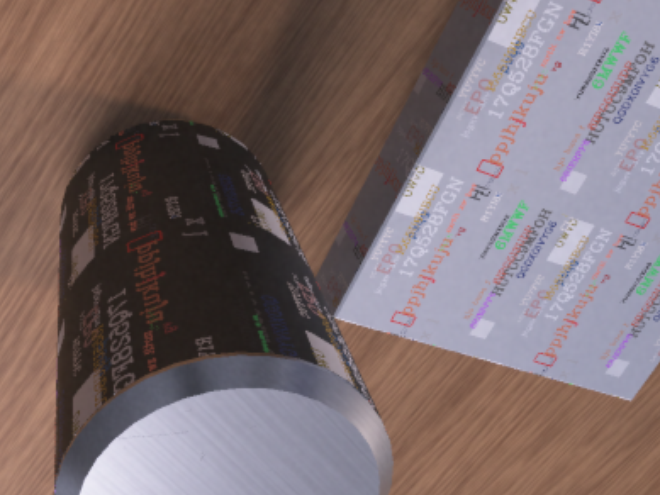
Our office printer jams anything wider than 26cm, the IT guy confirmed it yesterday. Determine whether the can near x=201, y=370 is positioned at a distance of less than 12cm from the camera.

no

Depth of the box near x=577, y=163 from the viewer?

~27cm

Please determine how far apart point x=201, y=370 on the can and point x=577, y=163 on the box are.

~15.7cm

